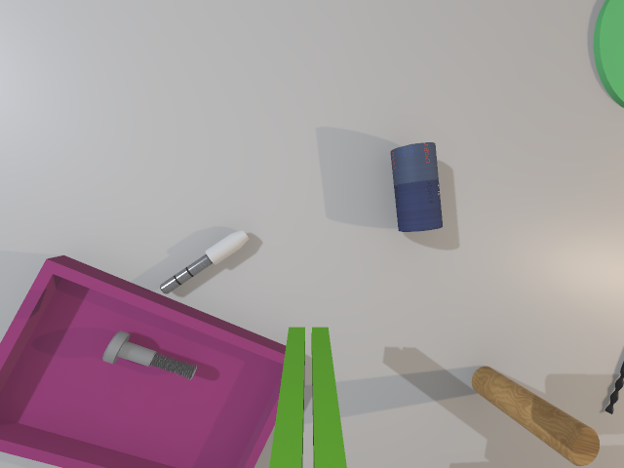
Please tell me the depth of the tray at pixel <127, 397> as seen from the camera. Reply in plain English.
That's 166 mm.
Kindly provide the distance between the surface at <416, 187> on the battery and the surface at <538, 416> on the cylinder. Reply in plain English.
The distance is about 144 mm.
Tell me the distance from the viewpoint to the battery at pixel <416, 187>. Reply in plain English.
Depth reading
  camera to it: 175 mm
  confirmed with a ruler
Depth: 175 mm.
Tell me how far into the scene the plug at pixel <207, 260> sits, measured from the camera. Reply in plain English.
The depth is 167 mm.
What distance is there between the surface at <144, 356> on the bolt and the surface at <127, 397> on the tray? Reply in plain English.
31 mm
